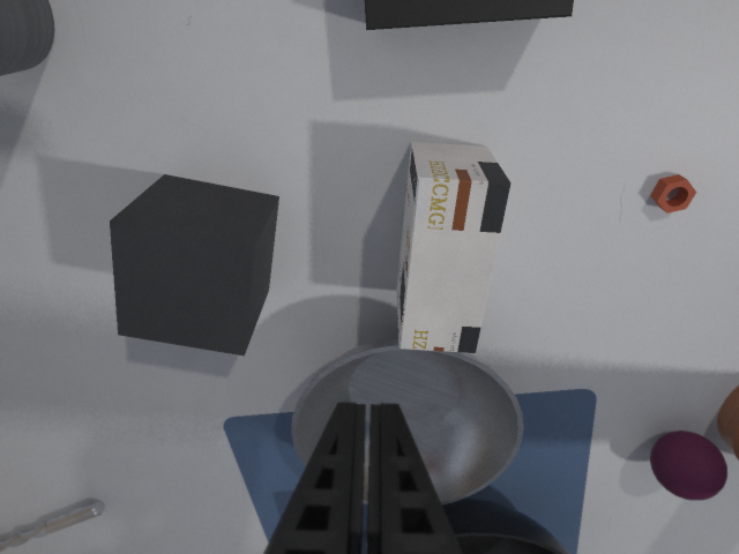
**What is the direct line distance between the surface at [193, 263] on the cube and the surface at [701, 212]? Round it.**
26 cm or so.

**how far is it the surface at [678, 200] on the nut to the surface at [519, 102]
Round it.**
Roughly 10 cm.

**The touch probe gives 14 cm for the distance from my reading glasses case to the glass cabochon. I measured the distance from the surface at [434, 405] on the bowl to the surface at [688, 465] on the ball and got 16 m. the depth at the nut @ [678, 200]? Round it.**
Maybe 25 cm.

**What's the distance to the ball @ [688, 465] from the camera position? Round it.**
31 cm, roughly.

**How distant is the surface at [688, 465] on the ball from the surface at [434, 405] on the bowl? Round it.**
I think there's been a mix-up: it looks like 16 cm, not 16 m.

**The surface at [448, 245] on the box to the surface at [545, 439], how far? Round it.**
20 cm or so.

